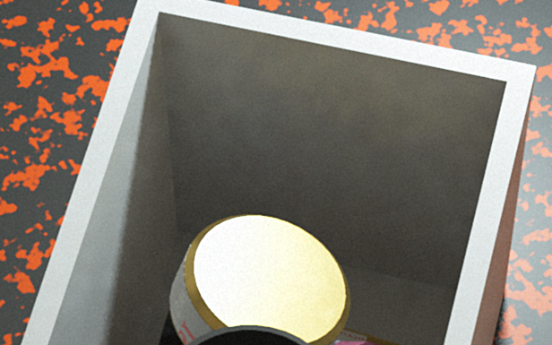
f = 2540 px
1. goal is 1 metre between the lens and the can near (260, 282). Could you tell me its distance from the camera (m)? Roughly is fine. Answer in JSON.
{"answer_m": 1.2}
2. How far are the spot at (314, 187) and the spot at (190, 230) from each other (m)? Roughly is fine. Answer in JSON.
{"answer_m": 0.1}
